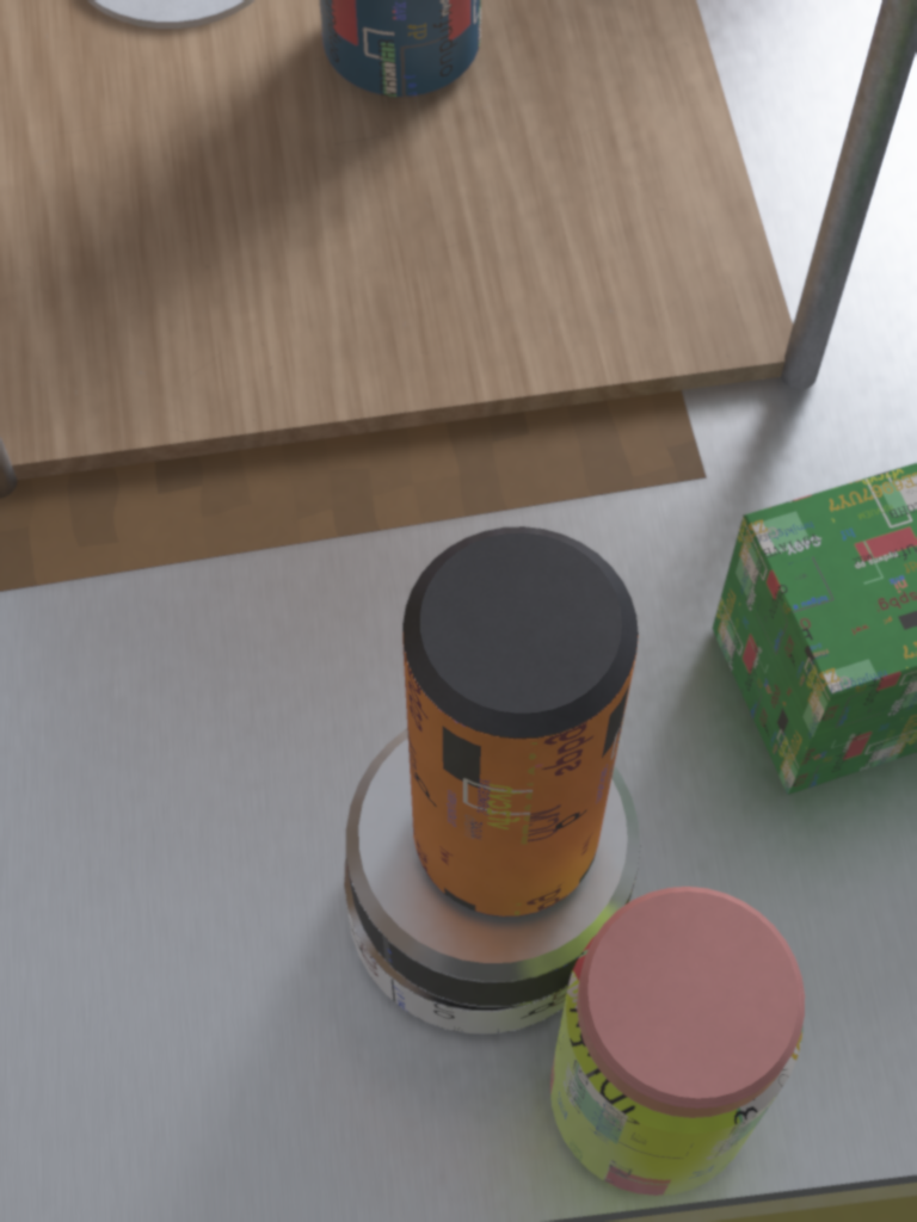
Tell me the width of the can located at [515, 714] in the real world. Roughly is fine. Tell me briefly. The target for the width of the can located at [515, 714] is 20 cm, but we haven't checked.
That'd be about 5 cm.
